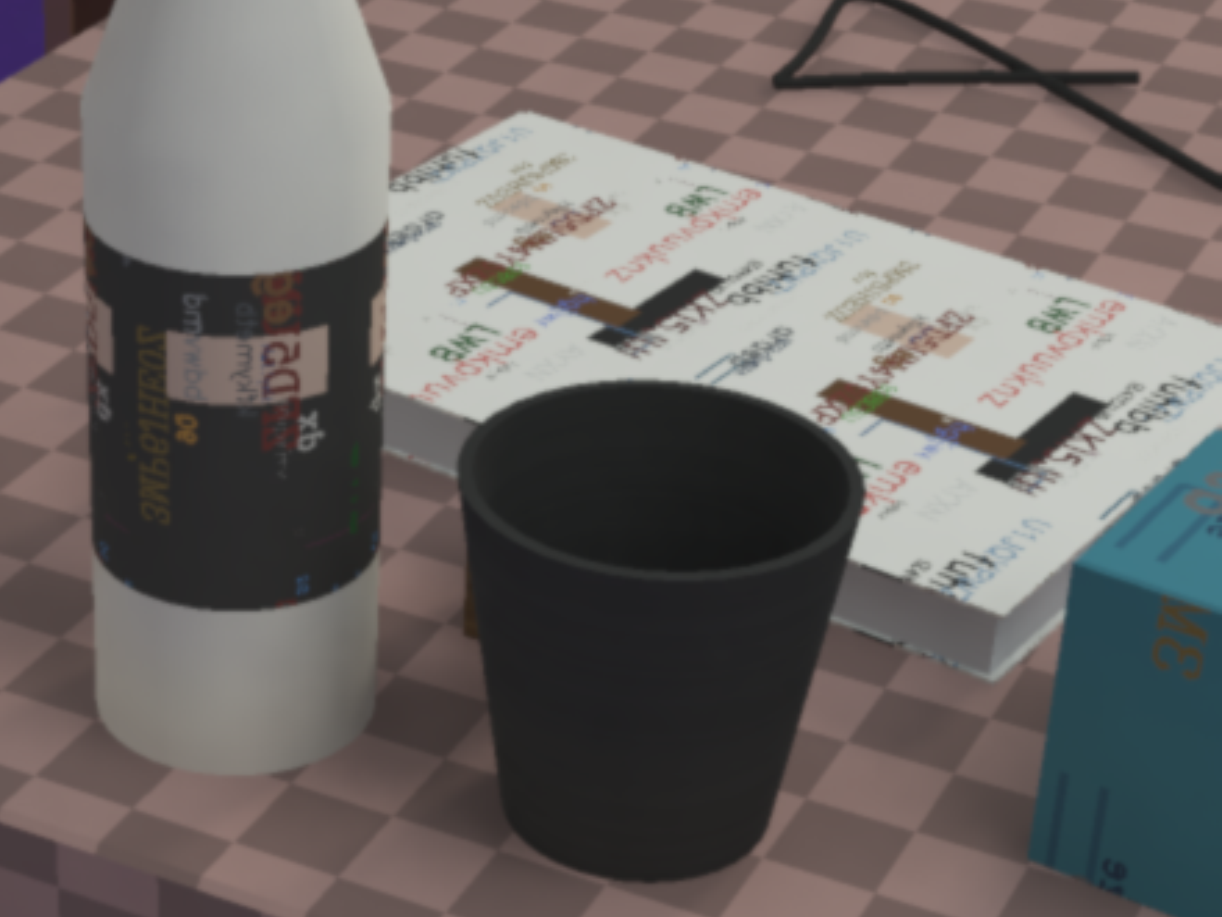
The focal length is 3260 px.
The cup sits 61 centimetres from the camera.
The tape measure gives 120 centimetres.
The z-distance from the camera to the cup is 120 centimetres.
